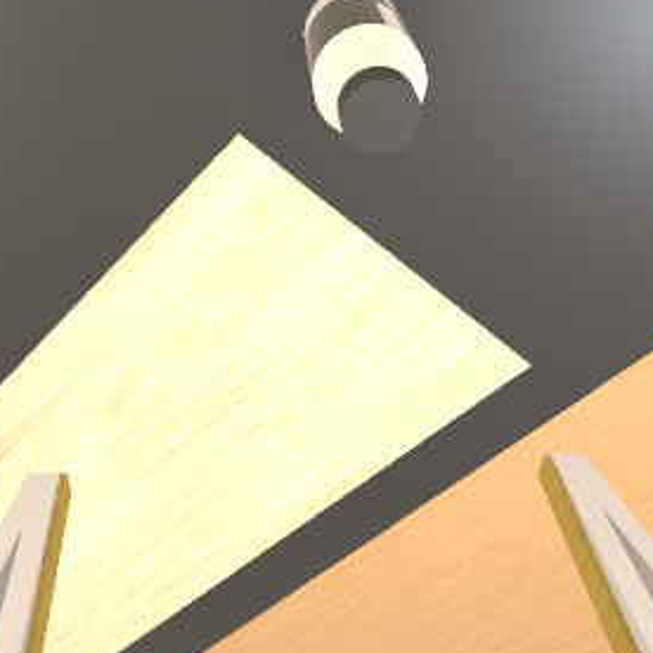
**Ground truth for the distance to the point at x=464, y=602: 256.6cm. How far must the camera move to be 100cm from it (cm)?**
156.6cm

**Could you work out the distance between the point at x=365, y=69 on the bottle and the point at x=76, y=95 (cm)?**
18.7cm

